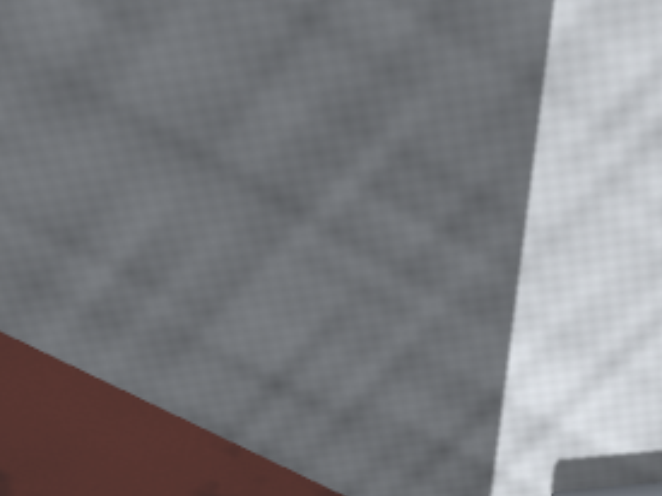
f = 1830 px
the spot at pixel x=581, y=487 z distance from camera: 24.7 cm.
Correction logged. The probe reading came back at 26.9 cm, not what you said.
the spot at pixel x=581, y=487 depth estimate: 26.9 cm.
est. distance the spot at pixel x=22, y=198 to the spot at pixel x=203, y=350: 3.4 cm.
